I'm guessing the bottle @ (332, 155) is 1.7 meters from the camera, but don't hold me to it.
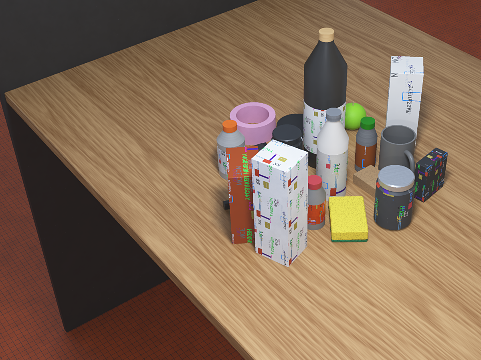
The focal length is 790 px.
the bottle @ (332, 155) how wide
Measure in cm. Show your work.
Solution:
Distance: about 155.5 cm
Edge pixels: (316, 153), (347, 155)
Apparent span = sqrt((347 - 316)^2 + (155 - 153)^2) = 31 px
Actual span = distance * apparent span / focal length = 155.5 * 31 / 790 = 6.1 cm
